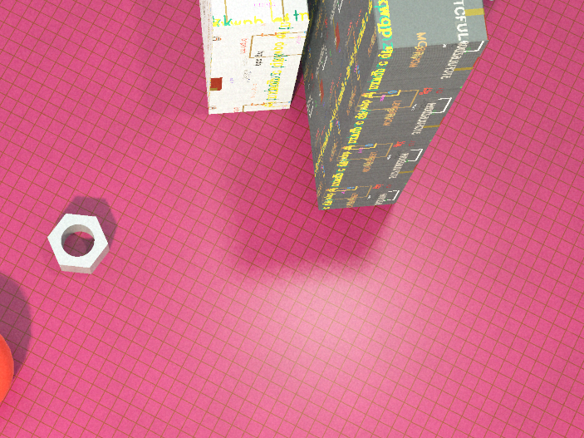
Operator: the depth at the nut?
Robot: 36.4 inches or so.
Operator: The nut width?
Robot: My estimate is 1.5 inches.
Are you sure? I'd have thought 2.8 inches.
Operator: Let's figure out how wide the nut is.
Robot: Around 1.5 inches across.
